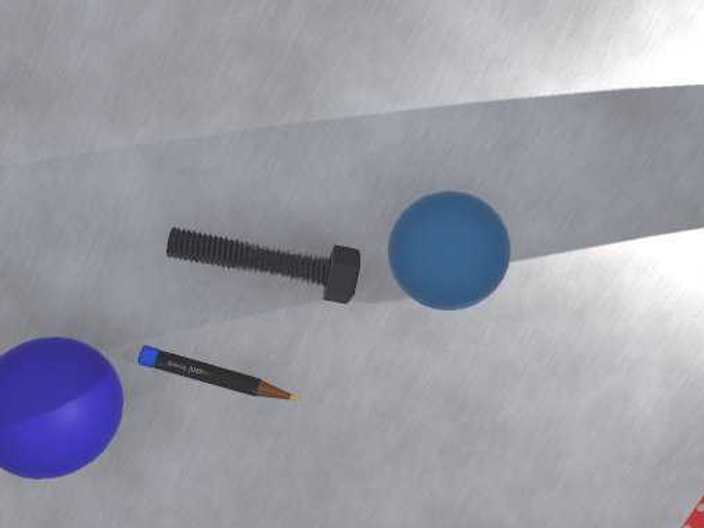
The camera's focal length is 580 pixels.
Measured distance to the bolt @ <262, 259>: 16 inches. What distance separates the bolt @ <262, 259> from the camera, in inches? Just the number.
16
